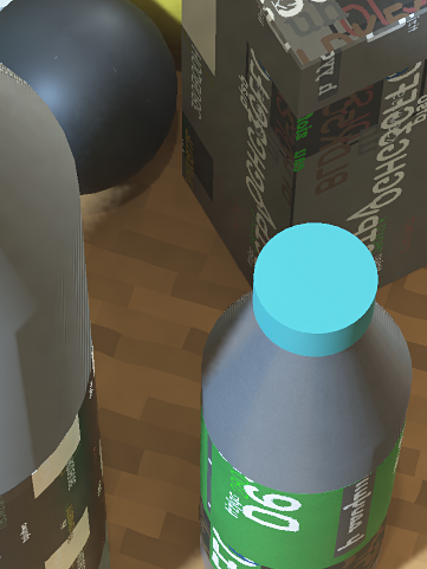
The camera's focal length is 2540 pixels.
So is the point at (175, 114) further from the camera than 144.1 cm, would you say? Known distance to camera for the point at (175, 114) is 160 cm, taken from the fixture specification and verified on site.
yes
